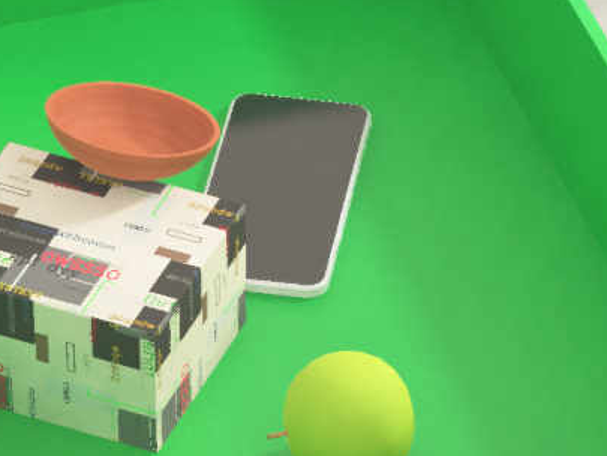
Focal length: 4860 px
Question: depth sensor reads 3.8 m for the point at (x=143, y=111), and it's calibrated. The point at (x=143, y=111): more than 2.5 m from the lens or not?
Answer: yes

